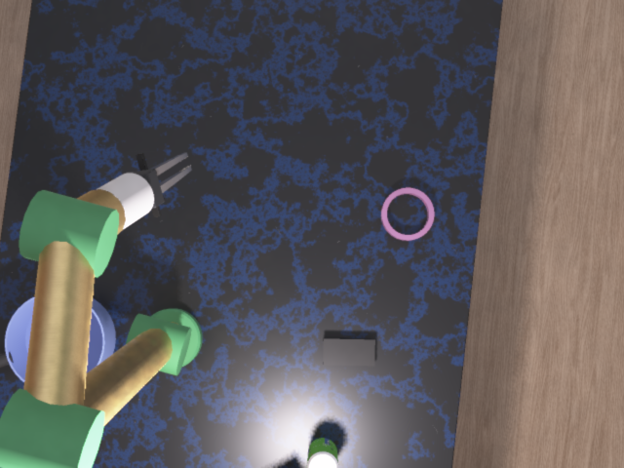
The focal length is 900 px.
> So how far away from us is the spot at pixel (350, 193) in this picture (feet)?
5.4 ft
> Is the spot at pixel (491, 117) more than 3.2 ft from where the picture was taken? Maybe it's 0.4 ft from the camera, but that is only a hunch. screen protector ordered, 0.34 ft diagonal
Yes
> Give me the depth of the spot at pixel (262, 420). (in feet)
5.3 ft
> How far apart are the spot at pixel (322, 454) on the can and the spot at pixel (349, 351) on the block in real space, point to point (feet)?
0.7 ft
